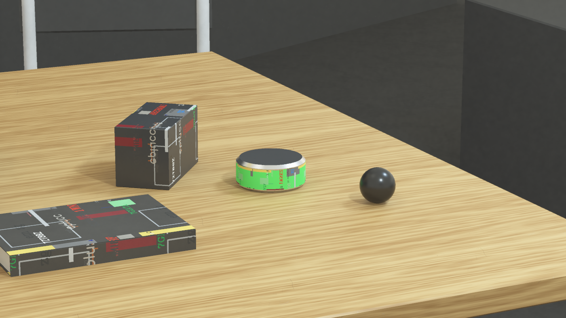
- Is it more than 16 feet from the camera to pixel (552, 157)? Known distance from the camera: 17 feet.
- yes
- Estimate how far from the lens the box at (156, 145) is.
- 8.3 feet
